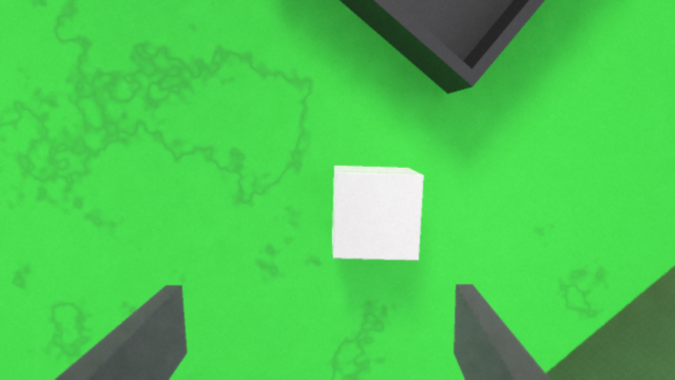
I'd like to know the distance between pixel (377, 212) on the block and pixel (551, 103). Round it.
about 4 inches
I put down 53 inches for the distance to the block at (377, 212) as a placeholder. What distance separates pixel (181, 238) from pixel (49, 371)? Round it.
about 4 inches
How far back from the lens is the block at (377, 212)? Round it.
about 7 inches
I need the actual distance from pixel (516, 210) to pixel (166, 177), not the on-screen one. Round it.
about 7 inches
